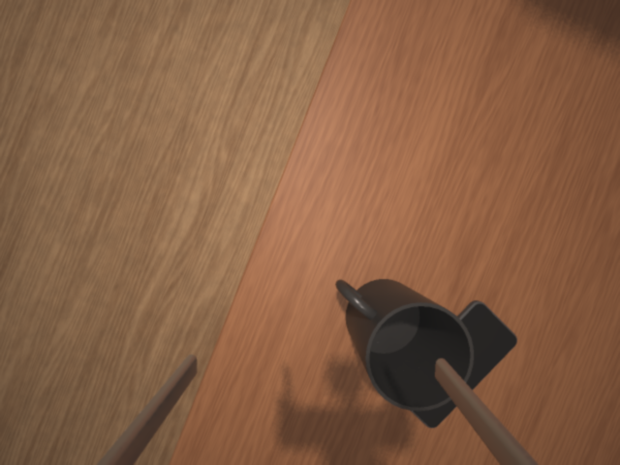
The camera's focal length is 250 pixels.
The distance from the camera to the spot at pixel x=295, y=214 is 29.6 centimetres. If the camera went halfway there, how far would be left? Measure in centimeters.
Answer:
14.8 centimetres
